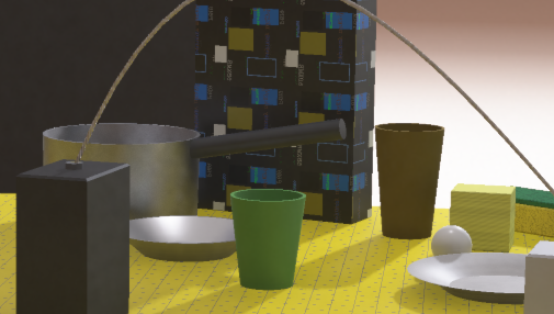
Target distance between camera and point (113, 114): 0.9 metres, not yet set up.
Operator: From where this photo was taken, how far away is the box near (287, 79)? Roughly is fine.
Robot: 2 metres
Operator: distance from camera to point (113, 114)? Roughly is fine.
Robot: 3.8 metres
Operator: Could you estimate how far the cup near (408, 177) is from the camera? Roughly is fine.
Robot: 1.9 metres
